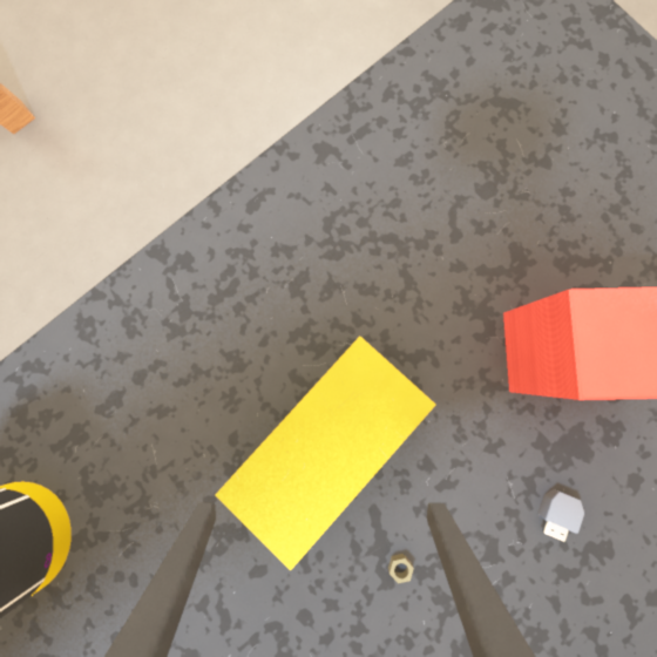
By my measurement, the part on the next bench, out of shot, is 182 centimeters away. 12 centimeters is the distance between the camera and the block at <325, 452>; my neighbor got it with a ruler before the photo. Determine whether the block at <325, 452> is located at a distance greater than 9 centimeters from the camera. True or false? true
